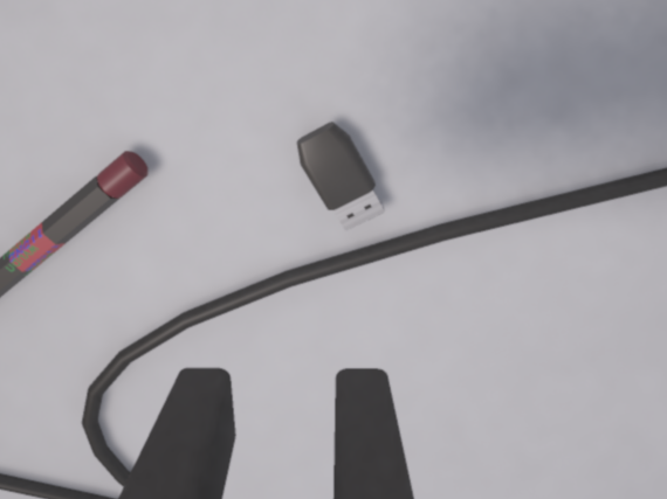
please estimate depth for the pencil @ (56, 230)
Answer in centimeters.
That's 20 centimetres.
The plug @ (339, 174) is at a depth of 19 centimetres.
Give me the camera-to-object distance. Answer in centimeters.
Using the given value, 19 centimetres.
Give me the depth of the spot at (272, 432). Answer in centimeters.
The depth is 25 centimetres.
